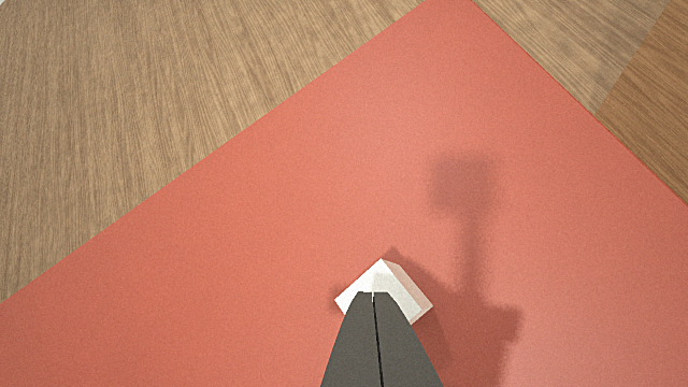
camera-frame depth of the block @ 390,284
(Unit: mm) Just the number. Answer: 167
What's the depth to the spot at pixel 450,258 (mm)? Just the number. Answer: 203
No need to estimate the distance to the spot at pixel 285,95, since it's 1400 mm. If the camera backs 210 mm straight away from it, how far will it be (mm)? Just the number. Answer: 1610
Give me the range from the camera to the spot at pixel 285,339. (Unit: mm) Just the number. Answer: 247
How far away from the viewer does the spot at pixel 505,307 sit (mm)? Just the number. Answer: 196
